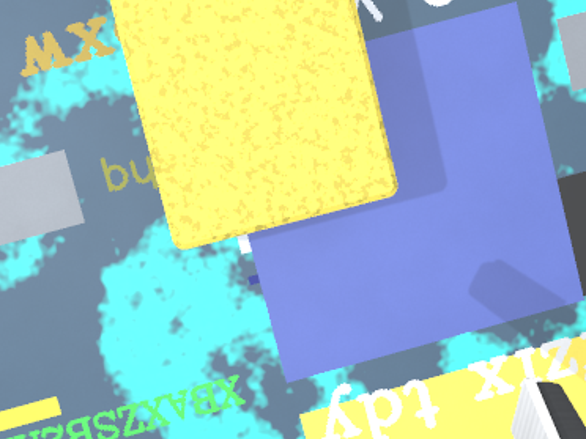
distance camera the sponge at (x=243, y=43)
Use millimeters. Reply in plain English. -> 254 mm from the camera.
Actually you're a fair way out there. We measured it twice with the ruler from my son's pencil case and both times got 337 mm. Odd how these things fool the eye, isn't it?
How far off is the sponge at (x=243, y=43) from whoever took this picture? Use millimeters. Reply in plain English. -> You said it's 337 mm.
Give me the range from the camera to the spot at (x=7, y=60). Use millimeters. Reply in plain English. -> 358 mm.
